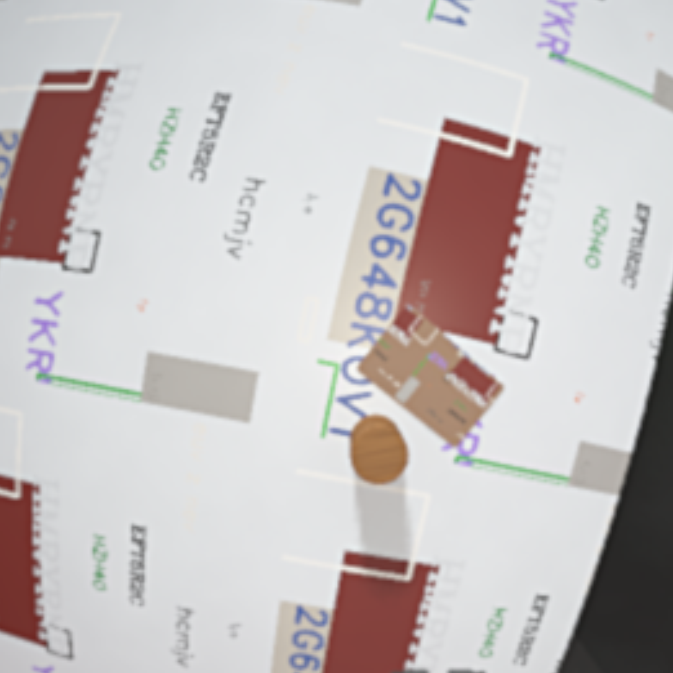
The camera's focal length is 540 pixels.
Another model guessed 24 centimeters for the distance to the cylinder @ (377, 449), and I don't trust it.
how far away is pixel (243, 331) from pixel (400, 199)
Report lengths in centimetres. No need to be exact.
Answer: About 13 centimeters, straight-line.
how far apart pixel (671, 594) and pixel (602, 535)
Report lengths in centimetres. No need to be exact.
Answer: 50 centimeters
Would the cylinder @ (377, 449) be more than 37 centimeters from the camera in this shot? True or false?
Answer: False.
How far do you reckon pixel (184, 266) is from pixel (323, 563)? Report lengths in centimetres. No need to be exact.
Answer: They're about 22 centimeters apart.
